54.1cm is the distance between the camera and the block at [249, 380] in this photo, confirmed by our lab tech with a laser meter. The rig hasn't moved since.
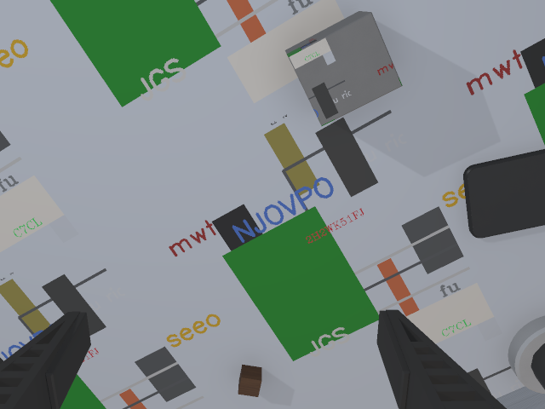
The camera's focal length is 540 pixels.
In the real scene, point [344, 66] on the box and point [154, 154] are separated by 18.6cm, point to point.
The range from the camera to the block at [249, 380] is 54.1cm.
